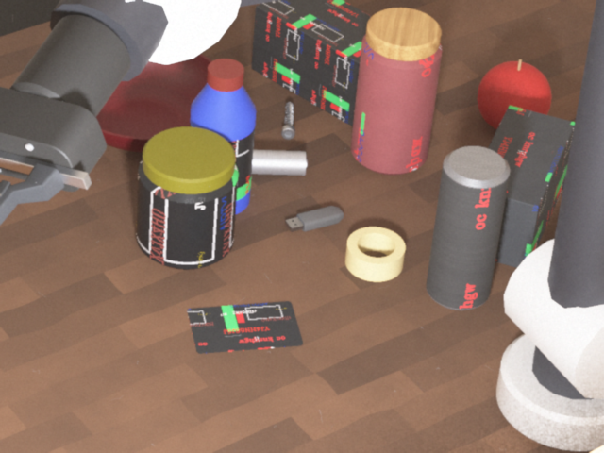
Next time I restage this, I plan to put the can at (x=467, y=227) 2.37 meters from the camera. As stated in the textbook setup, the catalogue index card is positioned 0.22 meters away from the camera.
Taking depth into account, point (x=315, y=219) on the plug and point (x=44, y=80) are 0.58 meters apart.
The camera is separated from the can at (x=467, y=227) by 1.73 meters.
